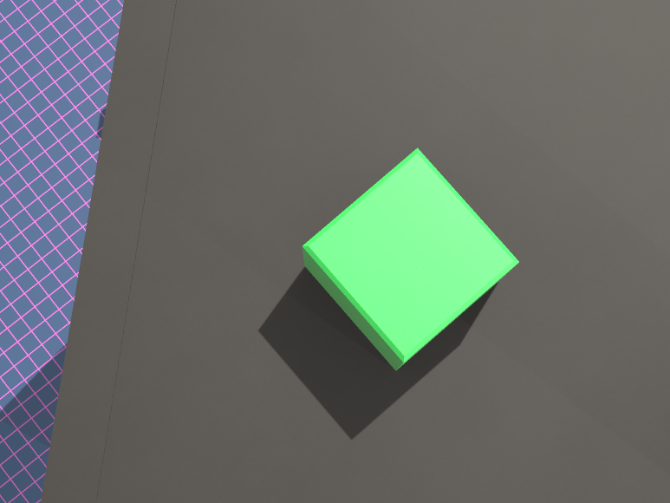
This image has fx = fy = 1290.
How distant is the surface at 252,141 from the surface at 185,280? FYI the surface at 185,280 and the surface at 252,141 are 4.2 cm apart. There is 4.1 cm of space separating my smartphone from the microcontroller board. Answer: 4.2 cm.
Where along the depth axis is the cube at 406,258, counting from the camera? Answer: 31 cm.
